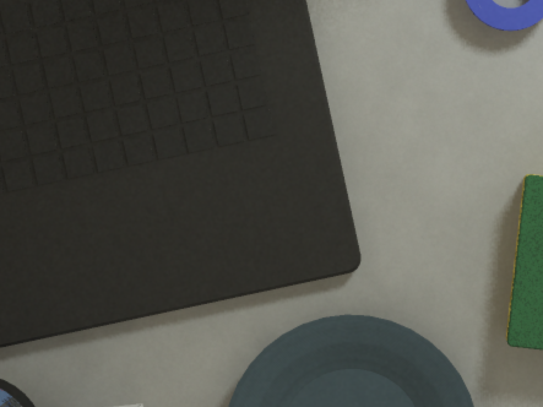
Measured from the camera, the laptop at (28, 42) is 6ft away.
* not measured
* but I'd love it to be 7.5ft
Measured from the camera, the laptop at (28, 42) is 6ft away.
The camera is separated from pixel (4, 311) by 6ft.
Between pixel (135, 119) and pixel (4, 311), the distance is 0.5ft.
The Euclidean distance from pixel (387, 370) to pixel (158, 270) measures 0.5ft.
